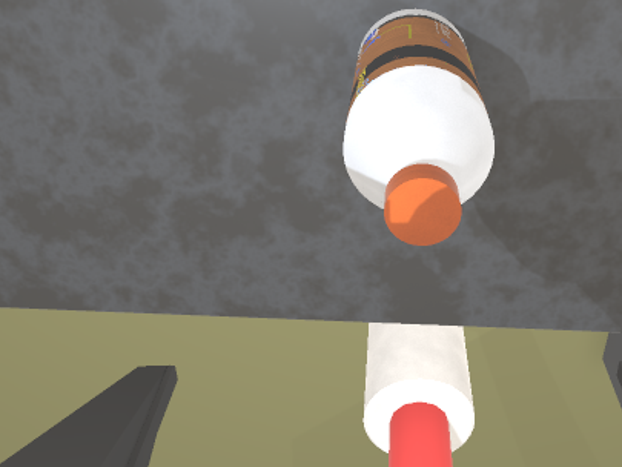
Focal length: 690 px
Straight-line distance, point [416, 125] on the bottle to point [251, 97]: 19 cm.
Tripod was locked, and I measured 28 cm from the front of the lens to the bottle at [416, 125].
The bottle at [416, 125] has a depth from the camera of 28 cm.
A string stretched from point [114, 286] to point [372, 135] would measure 31 cm.
